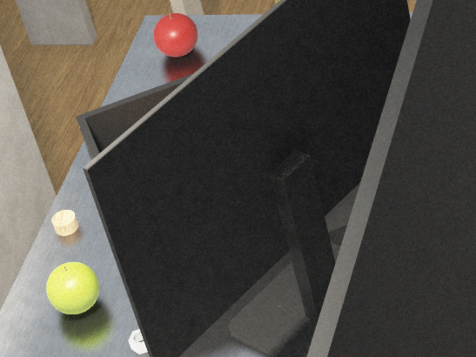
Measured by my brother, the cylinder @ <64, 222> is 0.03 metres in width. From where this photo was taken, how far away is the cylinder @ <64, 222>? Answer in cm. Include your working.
Real span = 3.0 cm (from the question)
Endpoints: (54, 226), (75, 218)
Span in pixels = √((75 - 54)² + (226 - 218)²) = 22 px
Focal length ≈ 1640 px
Distance = focal length × real span / span in pixels = 1640 × 3.0 / 22 = 223.6 cm
